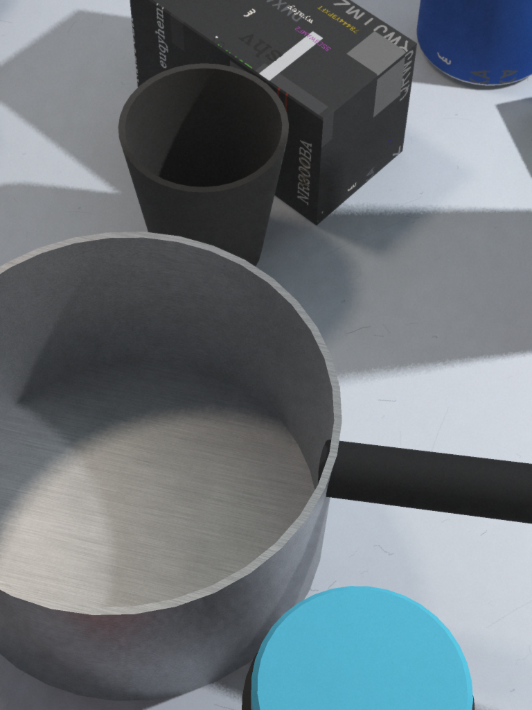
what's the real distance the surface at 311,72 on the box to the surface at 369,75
Estimated: 1.1 inches.

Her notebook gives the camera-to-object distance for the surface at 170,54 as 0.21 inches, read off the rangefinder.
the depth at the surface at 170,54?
It looks closer to 28.4 inches, so I'd double-check that 0.21 inches.

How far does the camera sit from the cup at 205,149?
It's about 27.7 inches away.

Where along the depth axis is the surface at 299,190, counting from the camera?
Approximately 28.3 inches.

